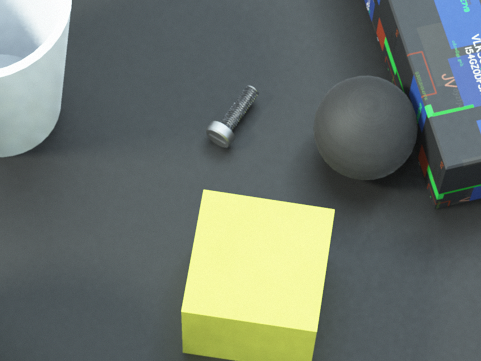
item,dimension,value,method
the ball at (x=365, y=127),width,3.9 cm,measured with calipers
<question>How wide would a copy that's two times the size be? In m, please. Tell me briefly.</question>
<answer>Going by the figure you gave, it's 0.078 m.</answer>
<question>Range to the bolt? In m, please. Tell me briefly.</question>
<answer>Depth: 0.656 m.</answer>
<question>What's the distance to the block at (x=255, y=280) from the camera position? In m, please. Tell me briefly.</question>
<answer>Depth: 0.594 m.</answer>
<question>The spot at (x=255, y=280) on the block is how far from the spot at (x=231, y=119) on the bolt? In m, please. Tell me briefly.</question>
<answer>It comes to 0.089 m.</answer>
